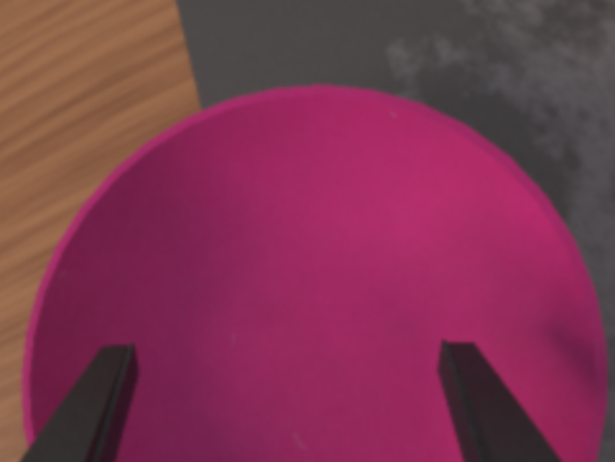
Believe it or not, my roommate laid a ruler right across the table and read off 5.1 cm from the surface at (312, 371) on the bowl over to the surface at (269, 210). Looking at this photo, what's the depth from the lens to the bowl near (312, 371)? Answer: 18.9 cm
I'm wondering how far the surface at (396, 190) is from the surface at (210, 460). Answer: 9.9 cm
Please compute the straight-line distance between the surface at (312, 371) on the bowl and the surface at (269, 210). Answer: 5.1 cm
